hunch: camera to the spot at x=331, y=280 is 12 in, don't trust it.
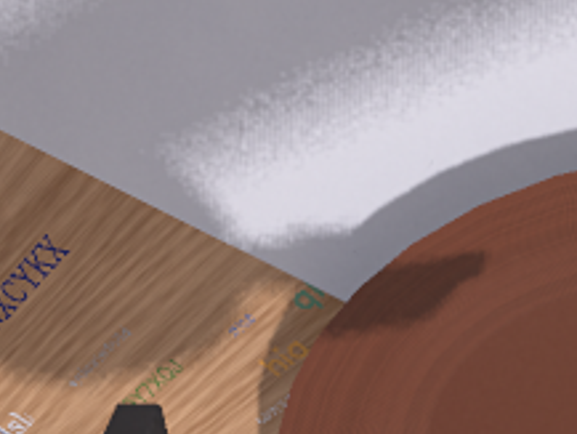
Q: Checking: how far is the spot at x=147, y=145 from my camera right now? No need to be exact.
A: About 8 in.
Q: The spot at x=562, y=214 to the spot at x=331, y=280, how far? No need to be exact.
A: About 3 in.
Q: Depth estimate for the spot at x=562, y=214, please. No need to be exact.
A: About 7 in.
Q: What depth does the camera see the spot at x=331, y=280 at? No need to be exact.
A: About 9 in.
